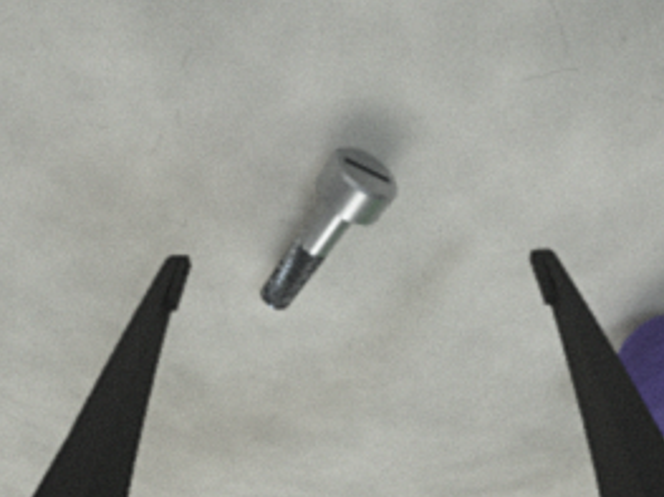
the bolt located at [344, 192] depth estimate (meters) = 0.15
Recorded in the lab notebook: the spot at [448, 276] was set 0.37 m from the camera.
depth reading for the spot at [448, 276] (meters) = 0.37
